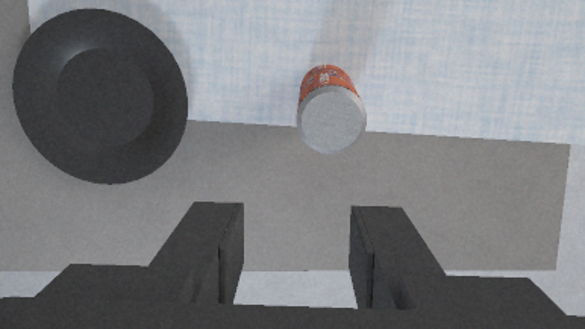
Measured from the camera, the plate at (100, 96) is 48 centimeters away.
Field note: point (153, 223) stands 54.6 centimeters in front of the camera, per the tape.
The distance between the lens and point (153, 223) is 54.6 centimeters.
